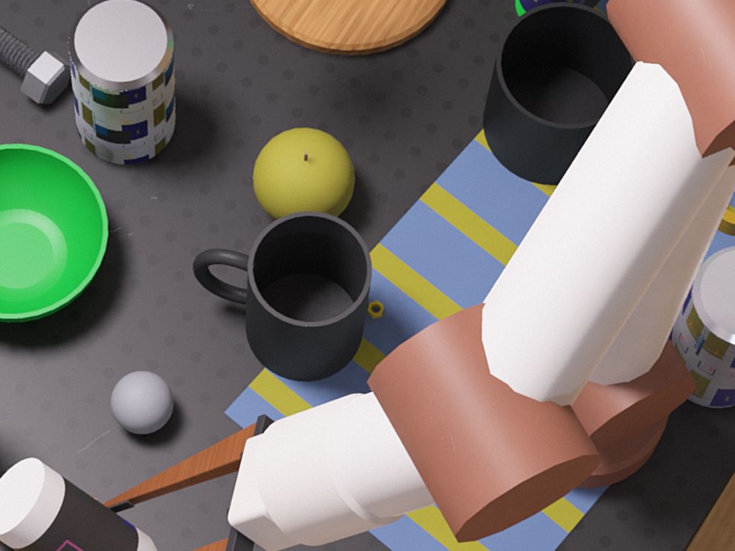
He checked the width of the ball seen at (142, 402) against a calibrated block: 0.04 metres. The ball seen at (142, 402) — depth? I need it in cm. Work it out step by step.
Actual span = 4.0 cm (your figure)
Edge pixels: (120, 424), (164, 380)
Span in pixels = sqrt((164 - 120)**2 + (424 - 380)**2) = 62 px
Focal length ~ 2720 px
Distance = focal length * actual span / span in pixels = 2720 * 4.0 / 62 = 175.5 cm
